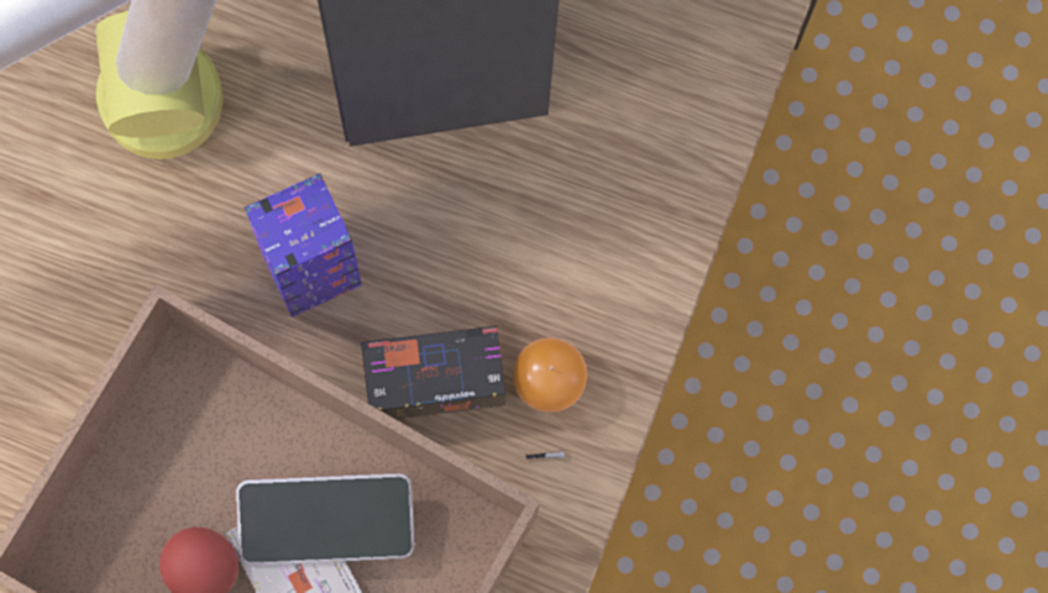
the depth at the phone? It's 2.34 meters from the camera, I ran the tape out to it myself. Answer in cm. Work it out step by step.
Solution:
Distance = 234.0 cm (your figure)
No estimate is needed, so the answer is 234.0 cm.
